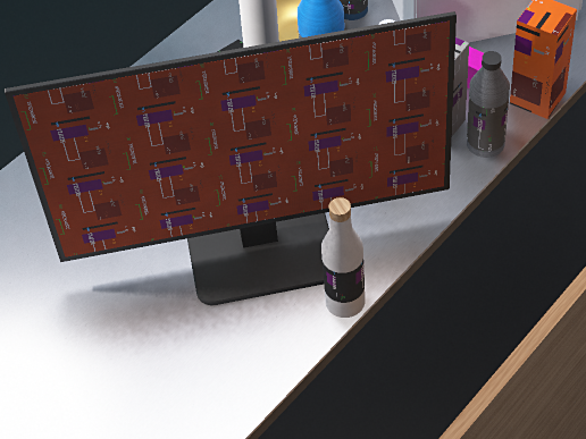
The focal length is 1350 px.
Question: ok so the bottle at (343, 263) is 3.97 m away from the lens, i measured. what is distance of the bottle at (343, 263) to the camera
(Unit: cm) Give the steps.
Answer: Distance: about 397.0 cm (given)
So the depth is 397.0 cm.
